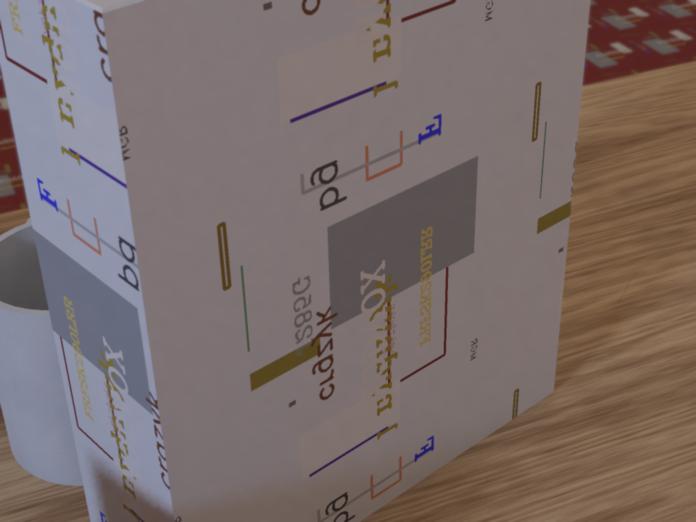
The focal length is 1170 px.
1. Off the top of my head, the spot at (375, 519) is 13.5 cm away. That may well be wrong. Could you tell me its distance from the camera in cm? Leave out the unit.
41.5
